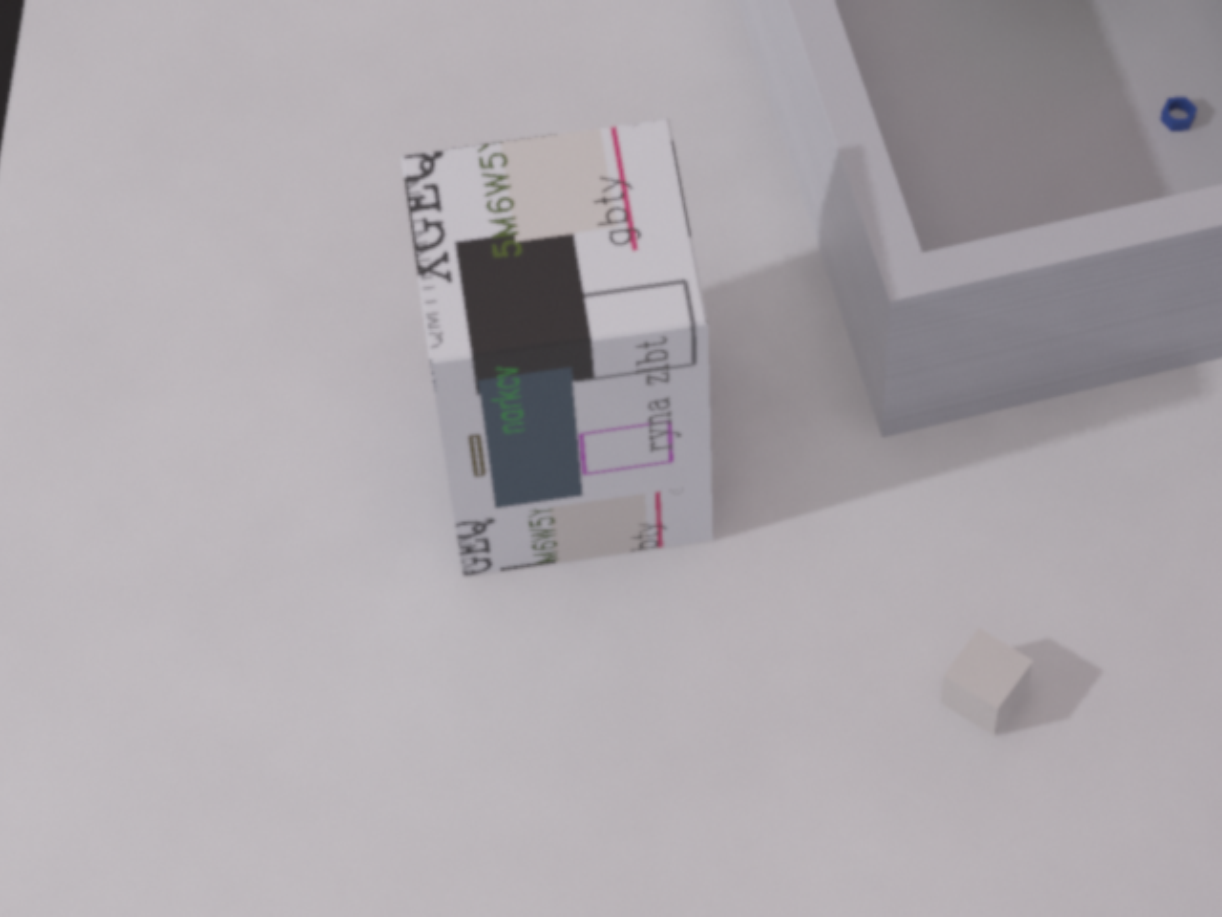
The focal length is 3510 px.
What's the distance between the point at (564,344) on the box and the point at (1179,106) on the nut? around 26.2cm
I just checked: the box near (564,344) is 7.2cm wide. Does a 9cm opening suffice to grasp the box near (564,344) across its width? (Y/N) Y
